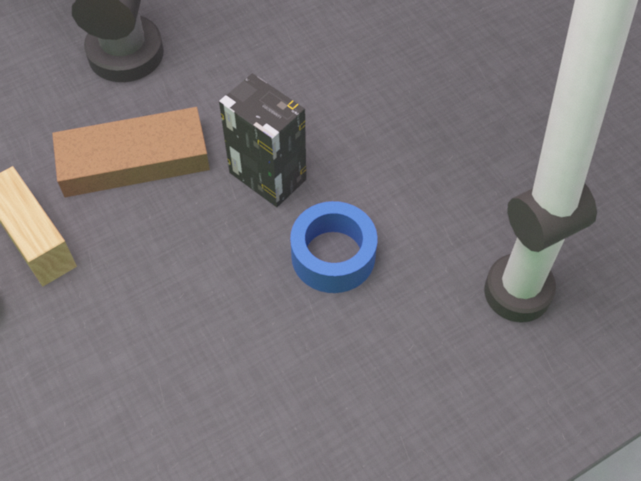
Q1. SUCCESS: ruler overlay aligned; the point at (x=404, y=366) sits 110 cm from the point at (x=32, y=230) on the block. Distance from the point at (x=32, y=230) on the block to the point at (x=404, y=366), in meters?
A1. 1.1 m

